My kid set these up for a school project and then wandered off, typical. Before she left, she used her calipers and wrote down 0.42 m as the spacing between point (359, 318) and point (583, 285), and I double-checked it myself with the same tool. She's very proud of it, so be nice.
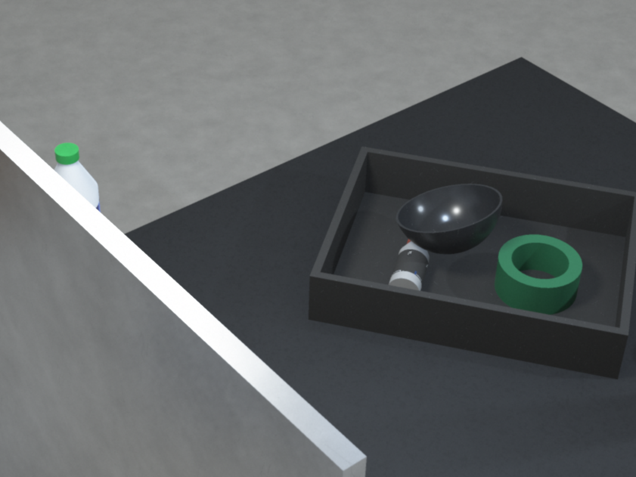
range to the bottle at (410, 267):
2.3 m
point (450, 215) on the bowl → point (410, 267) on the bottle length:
0.17 m
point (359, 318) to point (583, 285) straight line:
0.42 m
